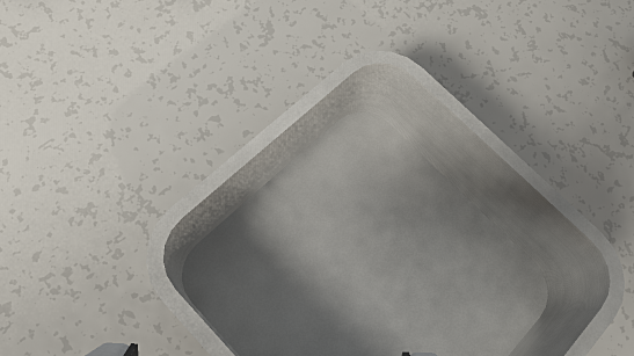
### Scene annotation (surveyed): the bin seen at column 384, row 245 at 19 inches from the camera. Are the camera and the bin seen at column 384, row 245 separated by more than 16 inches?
yes

